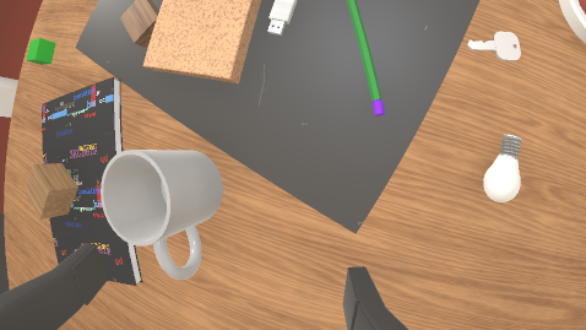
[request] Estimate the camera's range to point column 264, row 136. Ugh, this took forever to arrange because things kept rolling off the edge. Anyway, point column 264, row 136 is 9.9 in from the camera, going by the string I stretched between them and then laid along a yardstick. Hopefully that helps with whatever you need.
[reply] 9.9 in.
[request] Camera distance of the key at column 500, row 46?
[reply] About 7.9 in.
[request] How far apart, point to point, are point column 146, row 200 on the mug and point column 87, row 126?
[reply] About 5 in.
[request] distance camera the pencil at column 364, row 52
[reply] About 8.8 in.
